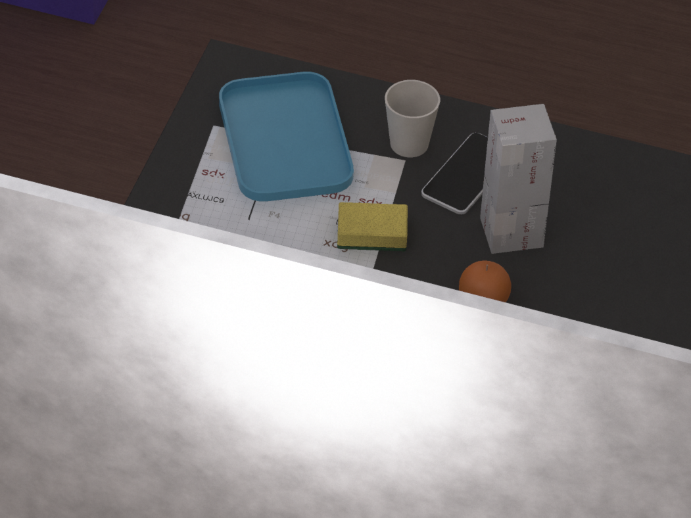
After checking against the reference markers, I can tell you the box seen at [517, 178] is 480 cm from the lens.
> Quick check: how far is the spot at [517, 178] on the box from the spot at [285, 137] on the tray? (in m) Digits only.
0.51
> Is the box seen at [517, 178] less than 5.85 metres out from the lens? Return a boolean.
True
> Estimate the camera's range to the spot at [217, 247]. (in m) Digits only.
4
